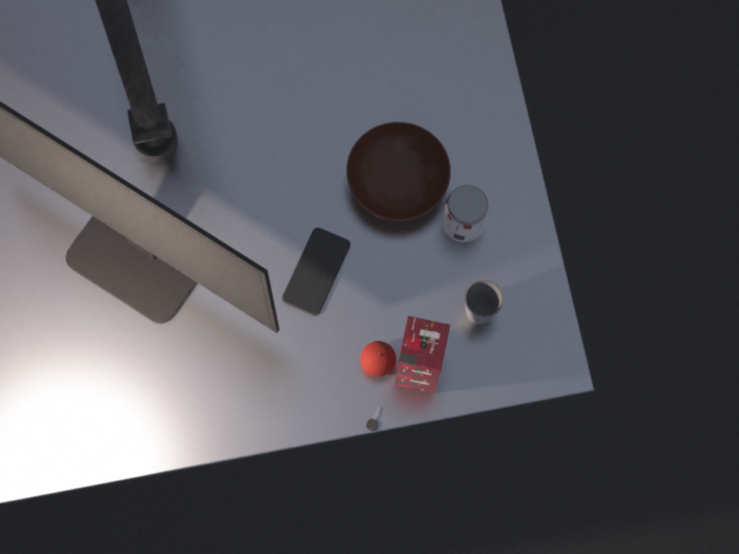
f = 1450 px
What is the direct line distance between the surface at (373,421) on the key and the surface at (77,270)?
approx. 0.57 m
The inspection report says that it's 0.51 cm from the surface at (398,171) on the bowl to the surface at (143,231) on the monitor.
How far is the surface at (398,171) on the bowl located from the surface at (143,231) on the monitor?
Roughly 0.51 m. The 0.51 cm figure must have the wrong number or unit.
